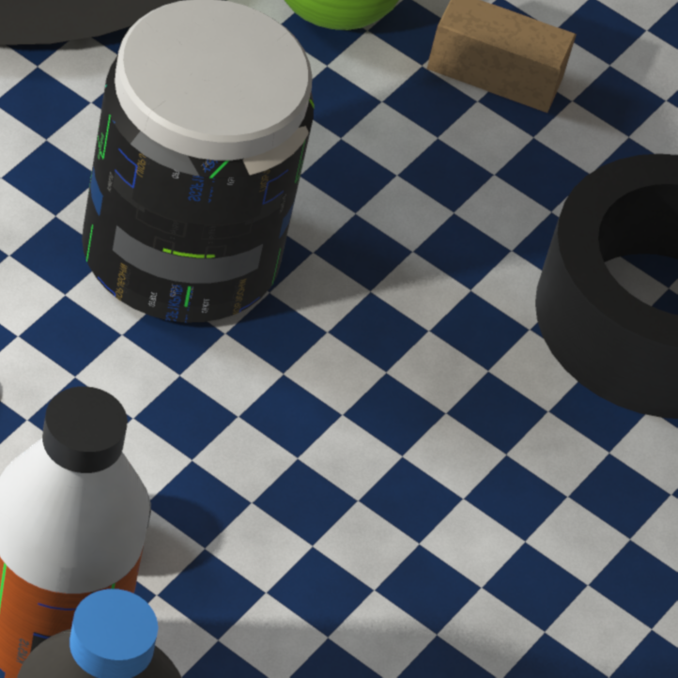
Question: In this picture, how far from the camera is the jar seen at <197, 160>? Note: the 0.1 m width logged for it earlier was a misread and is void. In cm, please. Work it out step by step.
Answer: Physical size ≈ 8.7 cm
Edges: (96, 137), (298, 183)
Size in the image = √((298 - 96)² + (183 - 137)²) = 207 px
Focal length ≈ 3440 px
Depth = focal length · physical size / size in the image = 3440 · 8.7 / 207 = 144.6 cm
